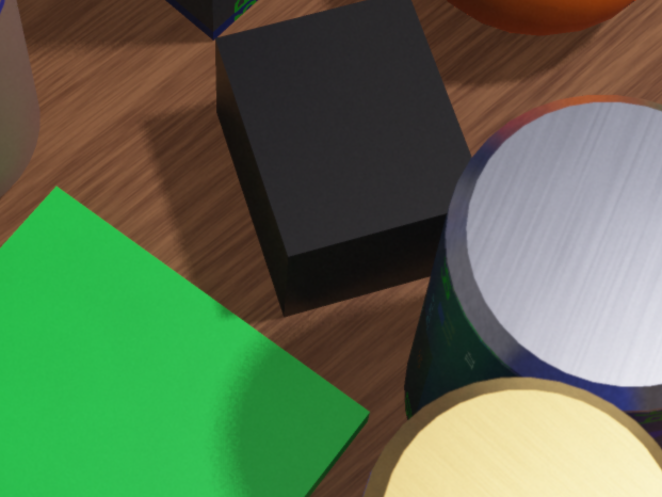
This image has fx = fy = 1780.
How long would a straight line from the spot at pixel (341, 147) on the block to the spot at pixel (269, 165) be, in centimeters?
roughly 1.9 centimetres
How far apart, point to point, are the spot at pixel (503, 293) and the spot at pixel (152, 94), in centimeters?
approx 17.2 centimetres
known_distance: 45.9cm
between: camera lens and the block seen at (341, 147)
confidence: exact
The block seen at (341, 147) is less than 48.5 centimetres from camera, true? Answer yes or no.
Yes
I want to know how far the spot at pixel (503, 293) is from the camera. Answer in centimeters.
The camera is 37.2 centimetres from the spot at pixel (503, 293).
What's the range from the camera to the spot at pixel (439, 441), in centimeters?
It's 34.6 centimetres away.
